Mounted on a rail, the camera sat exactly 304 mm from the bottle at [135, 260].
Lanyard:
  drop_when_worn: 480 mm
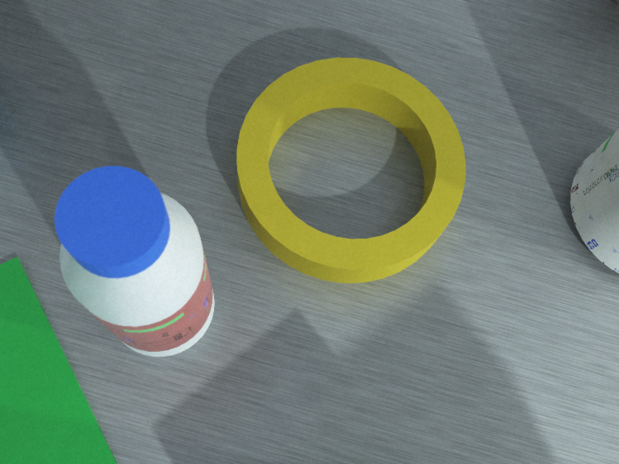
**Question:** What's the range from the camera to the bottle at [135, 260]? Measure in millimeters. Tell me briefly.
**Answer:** The camera is 304mm from the bottle at [135, 260].

